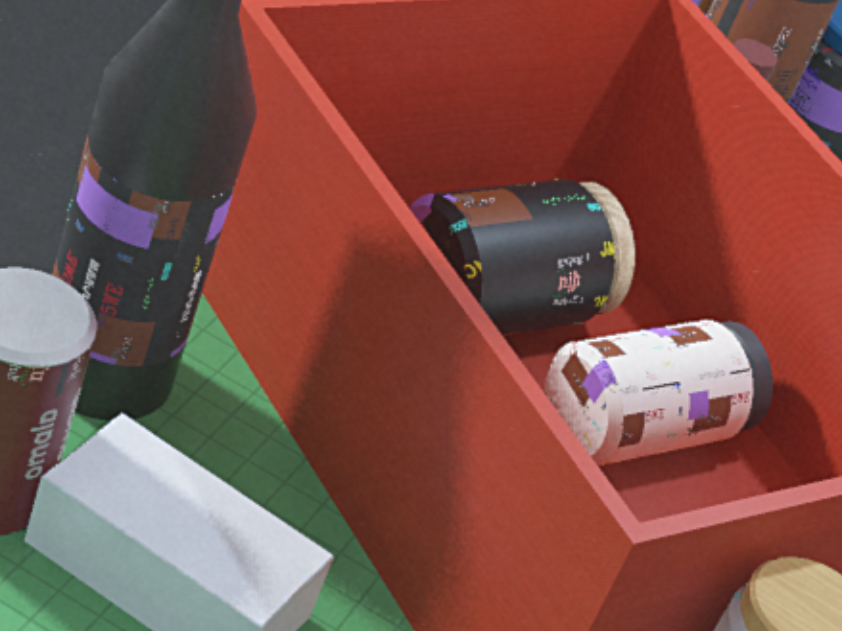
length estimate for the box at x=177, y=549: 138 mm
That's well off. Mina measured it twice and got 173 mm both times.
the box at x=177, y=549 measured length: 173 mm
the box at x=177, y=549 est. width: 95 mm
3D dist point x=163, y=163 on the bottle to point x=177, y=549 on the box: 228 mm
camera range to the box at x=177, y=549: 1285 mm
